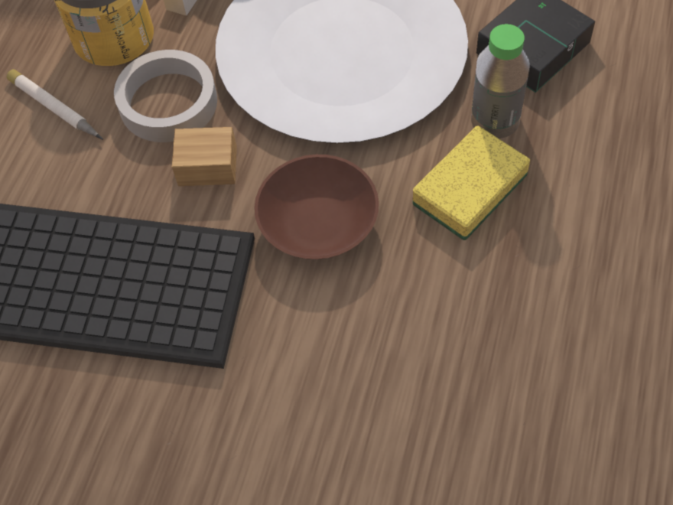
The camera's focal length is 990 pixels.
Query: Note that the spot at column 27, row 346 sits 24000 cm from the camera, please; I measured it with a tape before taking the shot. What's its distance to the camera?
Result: That 24000 cm doesn't fit this picture. I'd estimate 86.4 cm.
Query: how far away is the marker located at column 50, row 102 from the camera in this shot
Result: I'd say 98.4 cm.
